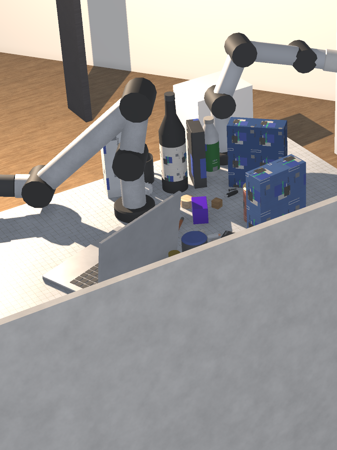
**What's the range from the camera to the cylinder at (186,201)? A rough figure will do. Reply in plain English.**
Its depth is about 333cm.

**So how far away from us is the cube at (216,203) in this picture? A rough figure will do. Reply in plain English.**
The cube at (216,203) sits about 332cm away.

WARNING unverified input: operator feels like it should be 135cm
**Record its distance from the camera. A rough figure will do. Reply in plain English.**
It's 332cm away.

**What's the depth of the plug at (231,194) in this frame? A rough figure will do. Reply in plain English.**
Depth: 338cm.

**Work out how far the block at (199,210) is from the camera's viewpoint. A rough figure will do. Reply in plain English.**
I'd estimate 324cm.

